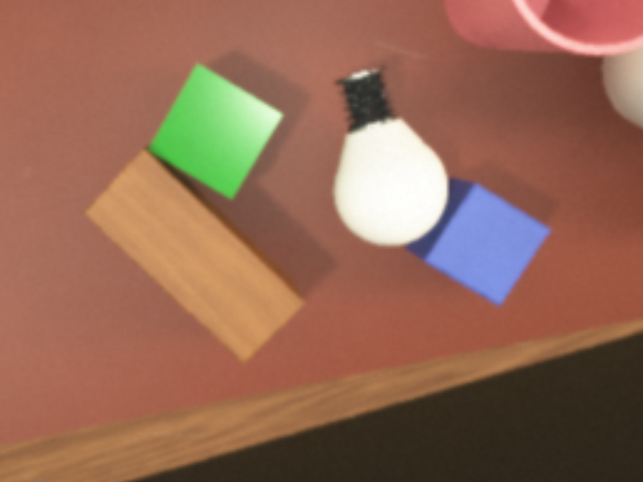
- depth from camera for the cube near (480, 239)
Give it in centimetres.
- roughly 39.4 centimetres
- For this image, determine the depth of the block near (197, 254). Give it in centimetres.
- roughly 36.6 centimetres
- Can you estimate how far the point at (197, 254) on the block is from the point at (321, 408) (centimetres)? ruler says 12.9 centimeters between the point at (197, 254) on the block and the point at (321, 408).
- 12.9 centimetres
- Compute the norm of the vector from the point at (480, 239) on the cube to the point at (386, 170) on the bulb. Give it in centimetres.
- roughly 5.8 centimetres
